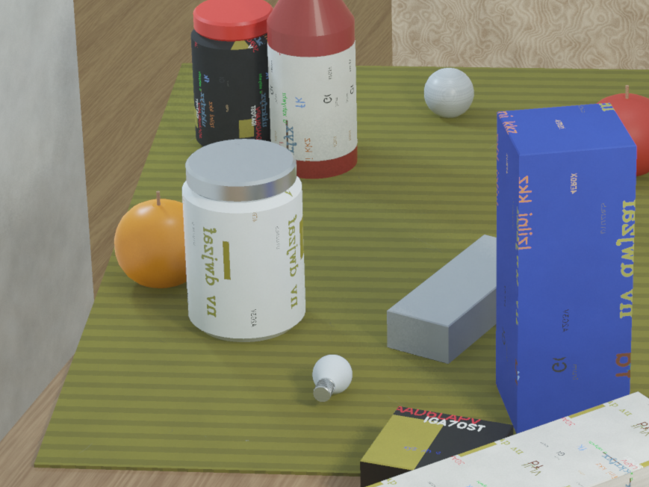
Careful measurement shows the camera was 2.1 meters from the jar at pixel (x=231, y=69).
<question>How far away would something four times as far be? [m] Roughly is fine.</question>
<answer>8.4</answer>
